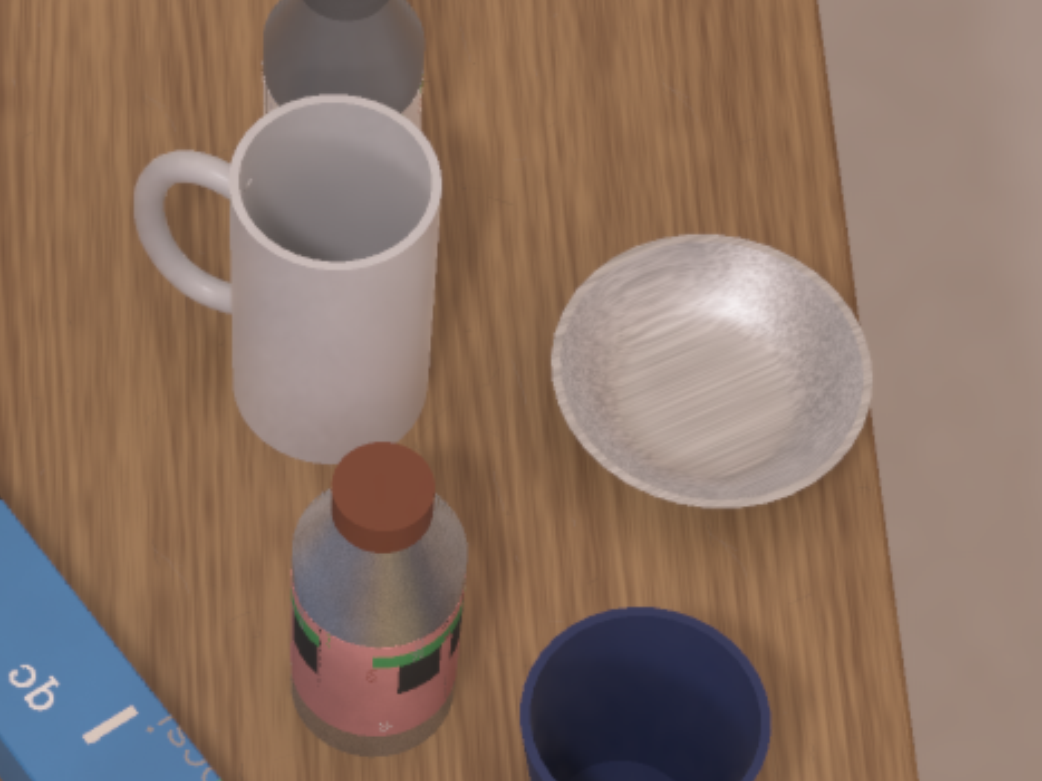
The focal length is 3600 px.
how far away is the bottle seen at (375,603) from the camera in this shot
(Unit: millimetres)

1058

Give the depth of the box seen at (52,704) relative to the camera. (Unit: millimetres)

1102

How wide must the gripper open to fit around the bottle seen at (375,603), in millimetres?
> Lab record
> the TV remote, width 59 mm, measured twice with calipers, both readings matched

51

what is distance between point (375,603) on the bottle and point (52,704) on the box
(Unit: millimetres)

113

